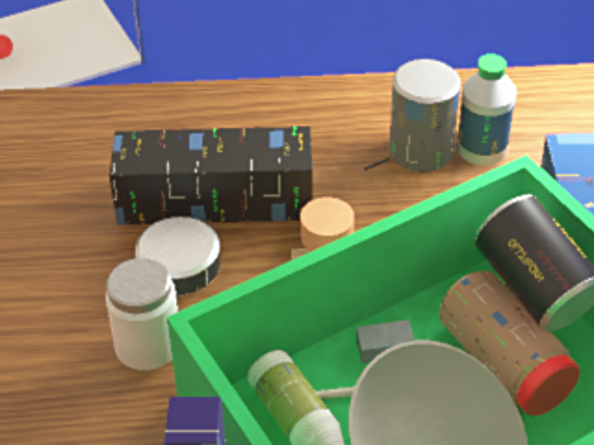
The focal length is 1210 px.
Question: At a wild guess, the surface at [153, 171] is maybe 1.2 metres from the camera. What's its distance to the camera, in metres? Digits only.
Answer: 1.264

